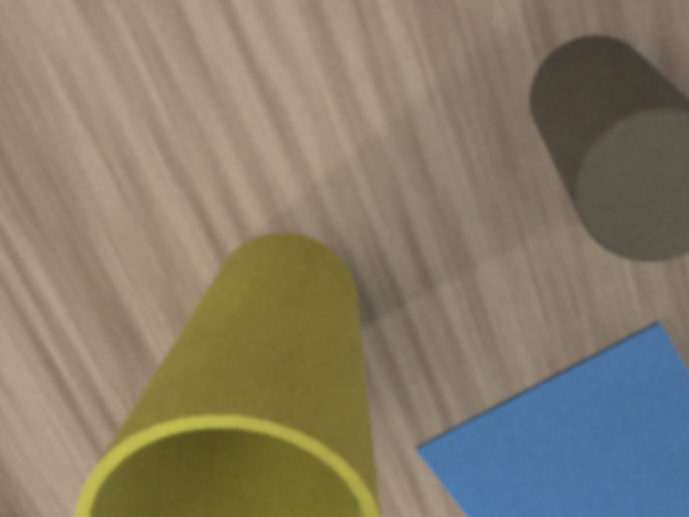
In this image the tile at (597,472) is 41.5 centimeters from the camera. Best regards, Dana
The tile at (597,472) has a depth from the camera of 41.5 centimeters.
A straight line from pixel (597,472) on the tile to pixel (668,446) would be 3.5 centimeters long.
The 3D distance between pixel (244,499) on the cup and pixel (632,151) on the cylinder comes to 17.9 centimeters.
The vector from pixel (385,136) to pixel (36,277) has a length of 15.9 centimeters.
